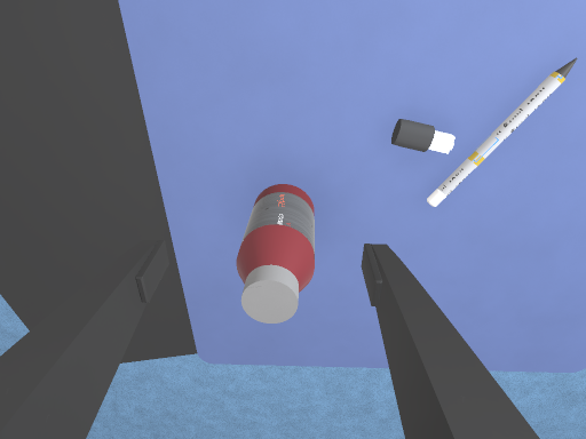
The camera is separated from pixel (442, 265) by 294 mm.
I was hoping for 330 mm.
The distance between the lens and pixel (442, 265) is 294 mm.
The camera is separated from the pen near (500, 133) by 232 mm.
